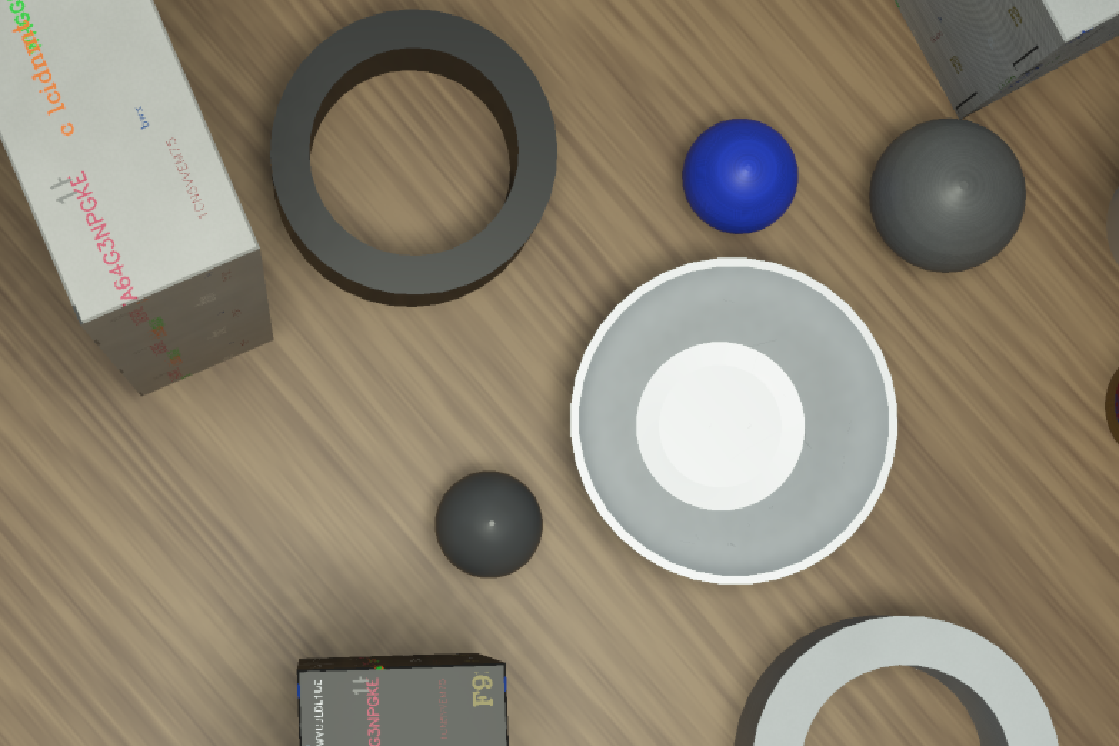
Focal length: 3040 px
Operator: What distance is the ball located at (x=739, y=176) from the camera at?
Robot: 1106 mm.
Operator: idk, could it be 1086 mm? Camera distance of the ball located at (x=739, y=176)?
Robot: 1106 mm.
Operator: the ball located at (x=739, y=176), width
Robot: 42 mm.
